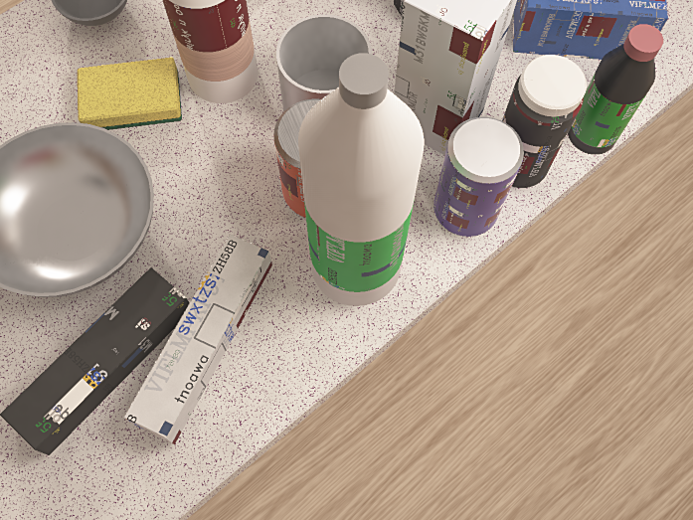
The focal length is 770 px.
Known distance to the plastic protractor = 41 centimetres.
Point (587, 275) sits 173 centimetres from the camera.
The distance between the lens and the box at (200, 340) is 68 centimetres.
